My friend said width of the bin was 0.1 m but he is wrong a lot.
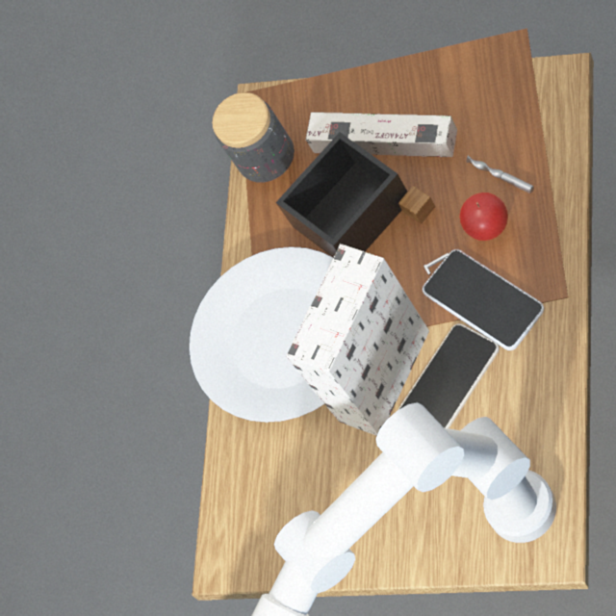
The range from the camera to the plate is 2.68 m.
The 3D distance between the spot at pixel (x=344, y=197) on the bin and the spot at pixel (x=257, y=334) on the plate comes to 0.22 m.
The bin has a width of 0.13 m.
